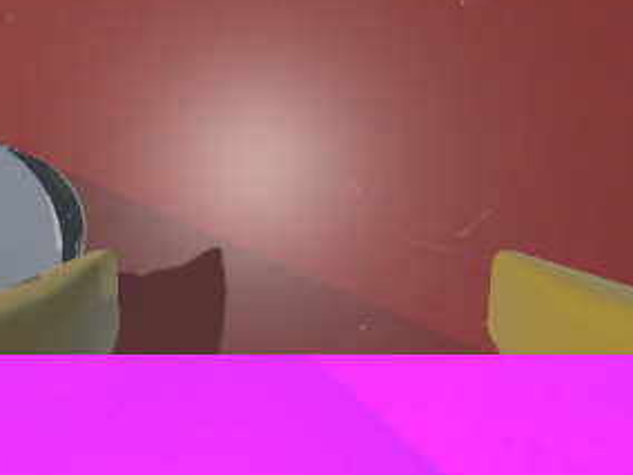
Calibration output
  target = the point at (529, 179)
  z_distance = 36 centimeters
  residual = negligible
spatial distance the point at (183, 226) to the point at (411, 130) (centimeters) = 12.7
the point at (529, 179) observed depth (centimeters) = 36
